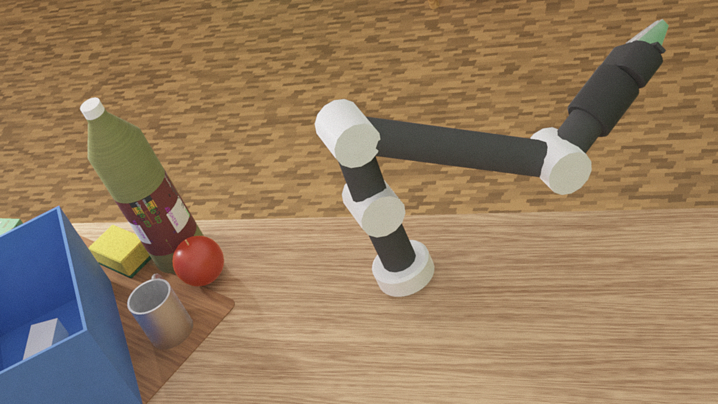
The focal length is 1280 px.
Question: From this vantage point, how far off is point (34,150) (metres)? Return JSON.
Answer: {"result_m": 3.93}

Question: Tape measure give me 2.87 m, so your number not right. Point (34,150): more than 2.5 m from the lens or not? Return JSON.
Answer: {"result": true}

